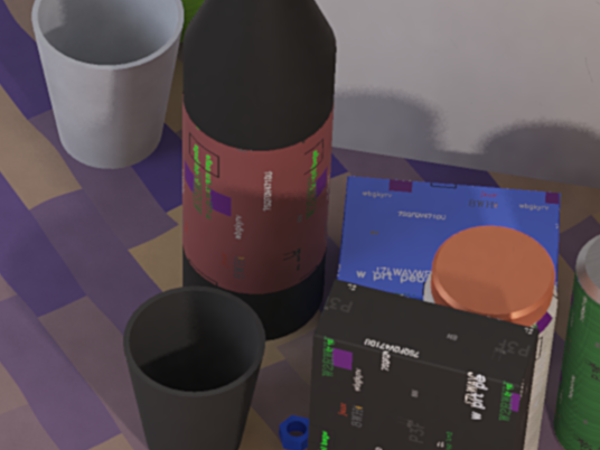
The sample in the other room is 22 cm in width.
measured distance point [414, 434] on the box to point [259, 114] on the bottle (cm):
18
